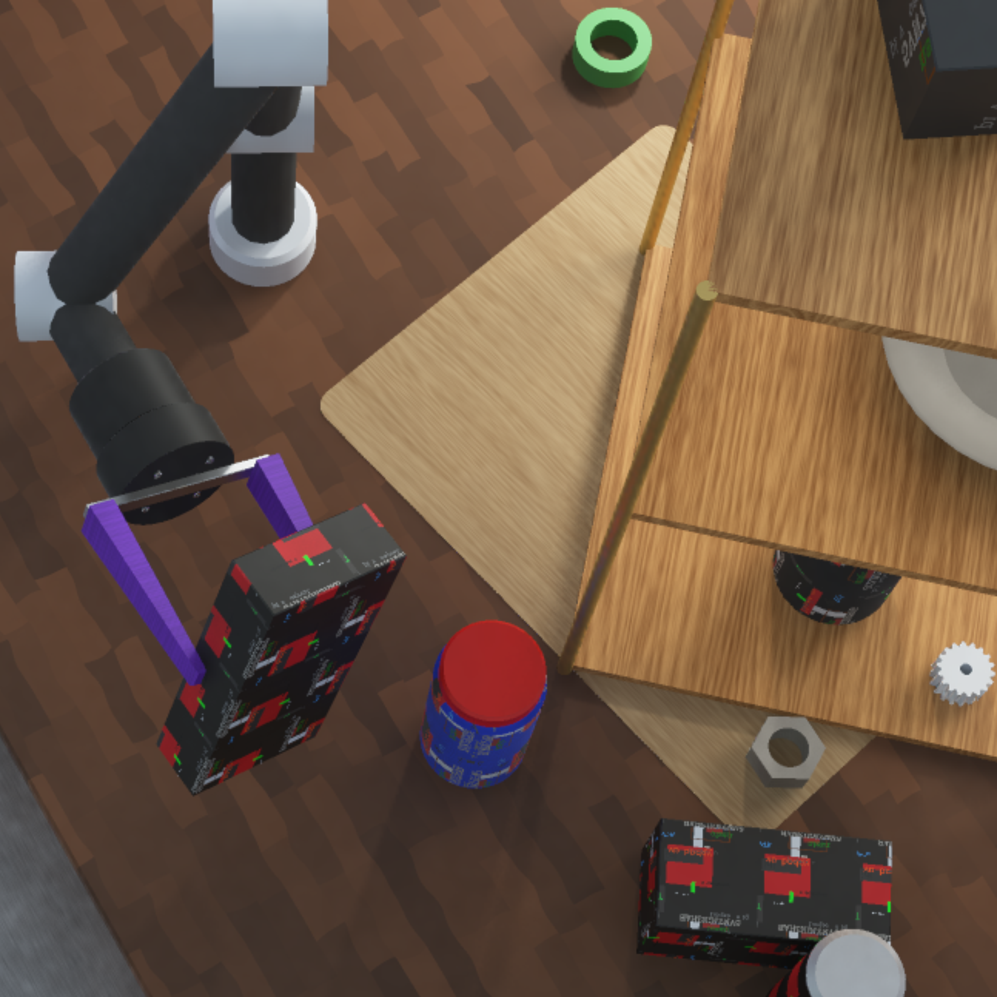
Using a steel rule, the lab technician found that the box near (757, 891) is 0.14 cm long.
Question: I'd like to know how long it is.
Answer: It looks closer to 0.14 m, so I'd double-check that 0.14 cm.

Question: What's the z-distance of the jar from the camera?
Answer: It's 1.35 m away.

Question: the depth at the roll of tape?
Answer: Close to 1.65 m.

